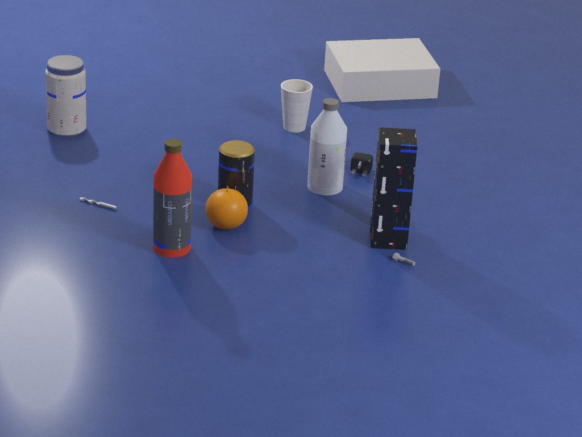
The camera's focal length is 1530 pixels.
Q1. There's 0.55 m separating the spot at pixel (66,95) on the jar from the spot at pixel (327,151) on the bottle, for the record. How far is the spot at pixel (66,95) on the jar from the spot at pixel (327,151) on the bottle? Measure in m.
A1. The segment joining the spot at pixel (66,95) on the jar and the spot at pixel (327,151) on the bottle has a length of 0.55 m.

